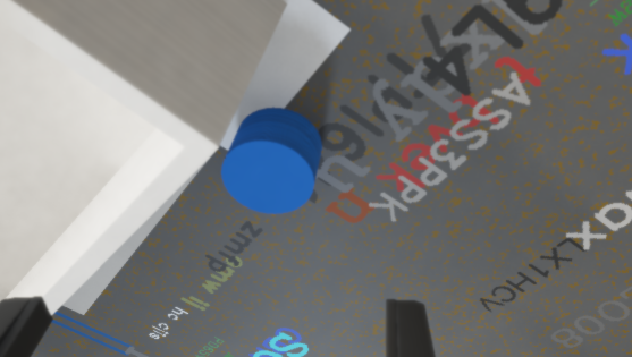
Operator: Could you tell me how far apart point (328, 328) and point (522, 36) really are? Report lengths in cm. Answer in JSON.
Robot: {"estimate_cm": 16.5}
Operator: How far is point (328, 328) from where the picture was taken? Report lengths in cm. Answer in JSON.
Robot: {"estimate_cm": 27.4}
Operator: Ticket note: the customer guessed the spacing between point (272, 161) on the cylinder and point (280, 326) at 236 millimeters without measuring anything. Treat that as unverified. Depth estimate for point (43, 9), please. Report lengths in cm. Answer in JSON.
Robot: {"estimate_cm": 10.6}
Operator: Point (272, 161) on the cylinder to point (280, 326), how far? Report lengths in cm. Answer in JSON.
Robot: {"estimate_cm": 11.6}
